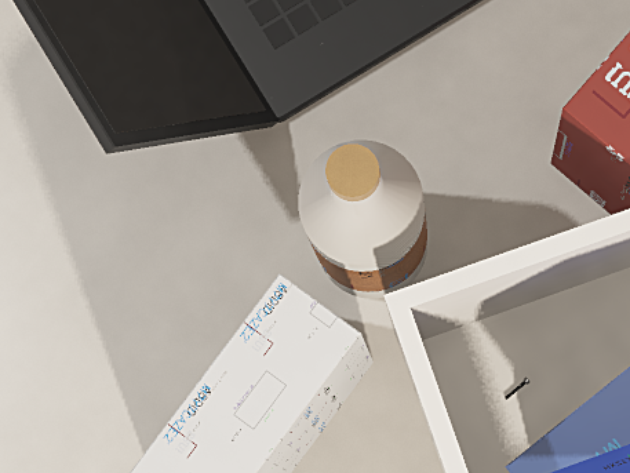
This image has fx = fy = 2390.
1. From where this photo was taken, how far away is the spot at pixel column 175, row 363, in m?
Approx. 1.63 metres
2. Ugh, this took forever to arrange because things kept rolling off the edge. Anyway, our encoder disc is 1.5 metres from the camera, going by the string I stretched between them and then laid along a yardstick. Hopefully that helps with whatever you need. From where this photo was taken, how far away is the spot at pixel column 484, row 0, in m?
Approx. 1.65 metres
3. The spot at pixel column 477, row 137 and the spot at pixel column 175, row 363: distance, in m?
Approx. 0.26 metres
